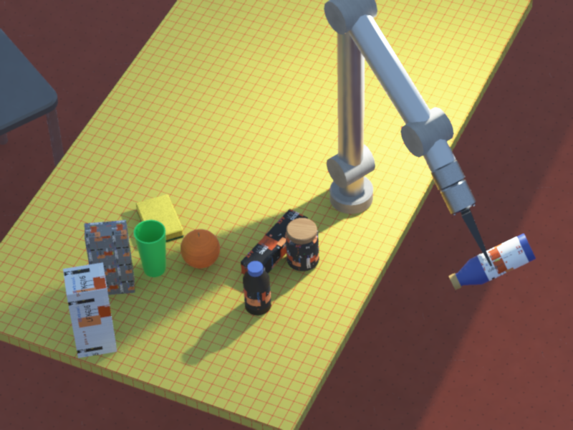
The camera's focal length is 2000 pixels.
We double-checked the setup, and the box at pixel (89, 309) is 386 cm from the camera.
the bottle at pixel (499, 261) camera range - 382 cm
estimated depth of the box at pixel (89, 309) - 386 cm
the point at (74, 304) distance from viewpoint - 384 cm
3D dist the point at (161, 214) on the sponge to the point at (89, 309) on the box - 39 cm
